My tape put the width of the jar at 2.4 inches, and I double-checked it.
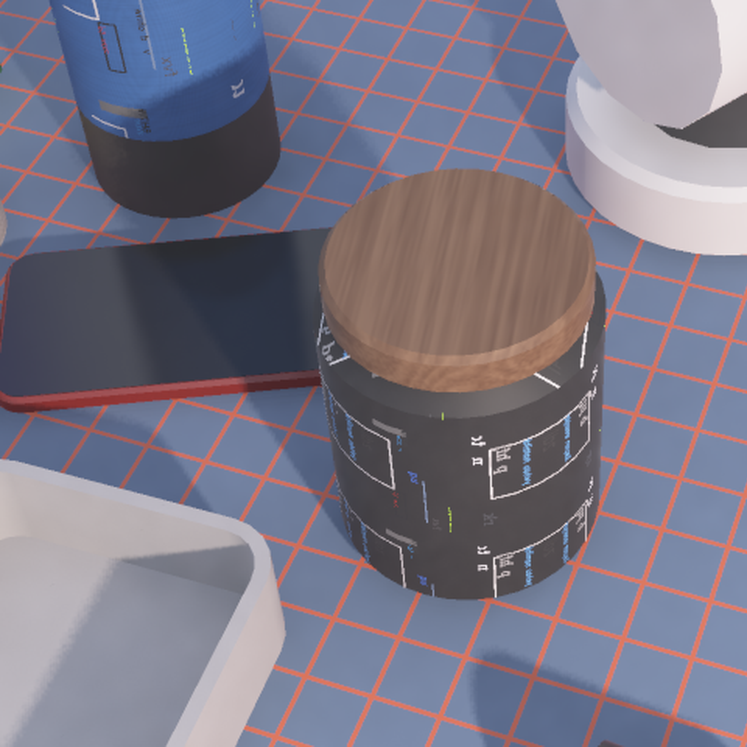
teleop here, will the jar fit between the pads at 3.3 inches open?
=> Yep
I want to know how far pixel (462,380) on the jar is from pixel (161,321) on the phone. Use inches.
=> It comes to 5.6 inches.
